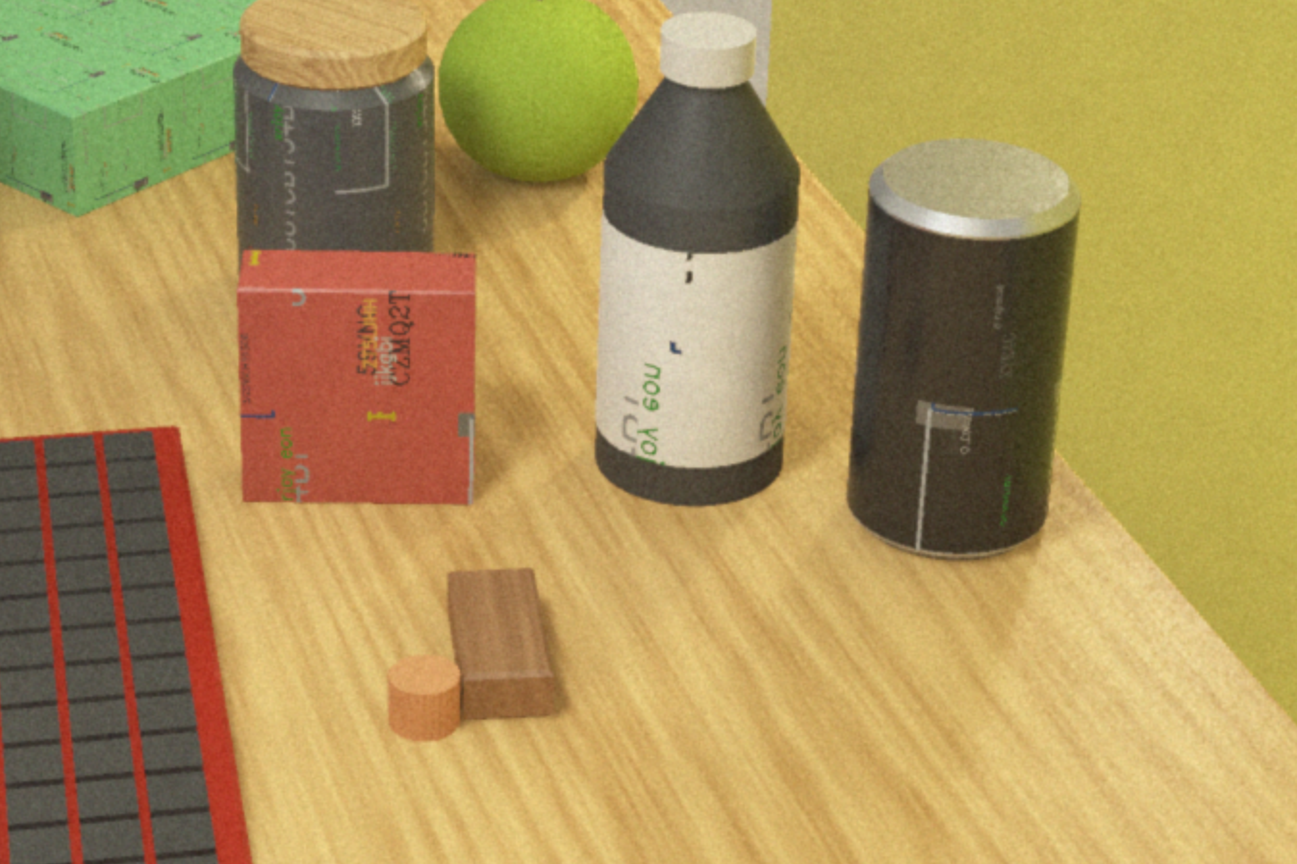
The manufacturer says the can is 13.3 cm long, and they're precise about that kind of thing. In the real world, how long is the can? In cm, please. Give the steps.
True size ≈ 13.3 cm, as given
No estimate is needed, so the answer is 13.3 cm.
